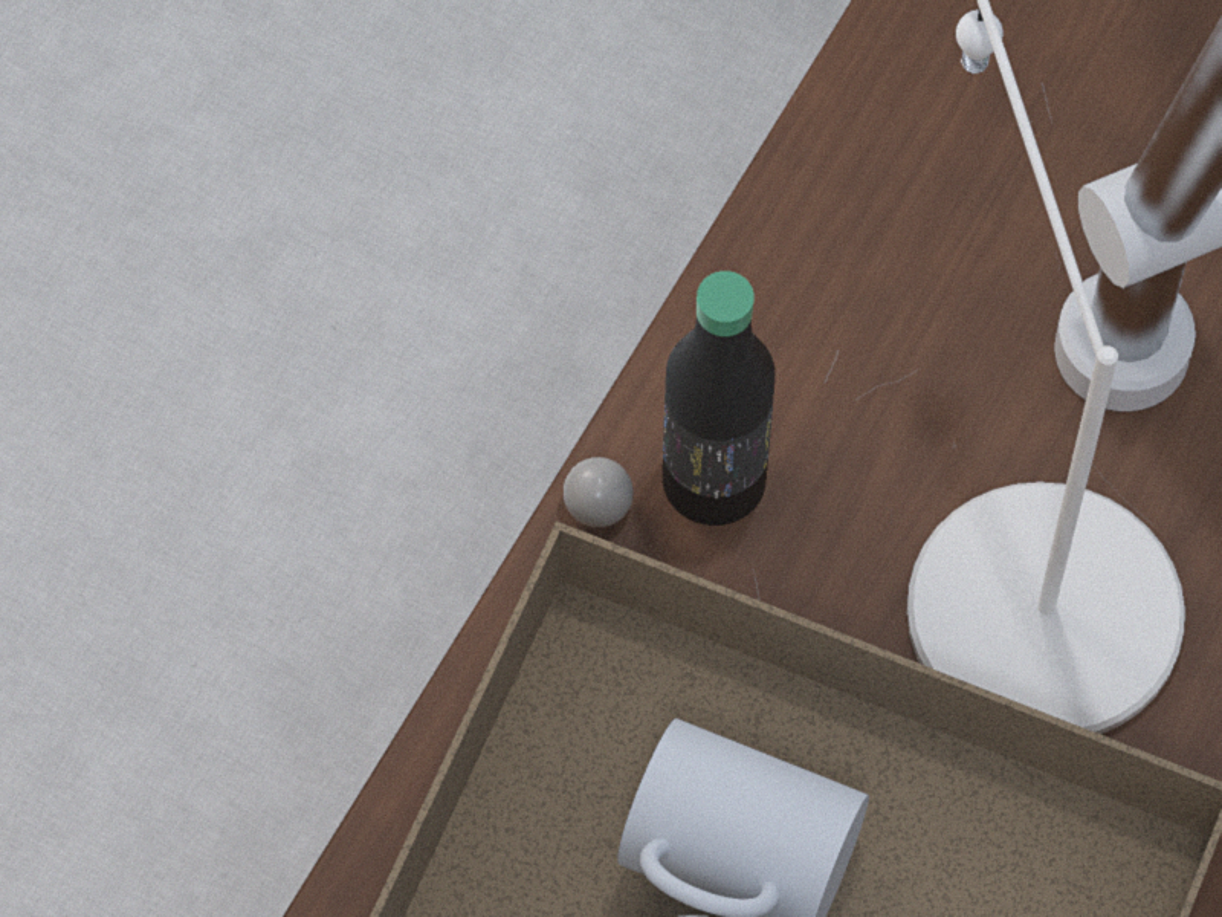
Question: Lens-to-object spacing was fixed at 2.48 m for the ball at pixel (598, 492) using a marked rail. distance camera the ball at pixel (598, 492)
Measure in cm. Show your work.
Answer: Depth ≈ 248.0 cm (your figure)
Answer: 248.0 cm
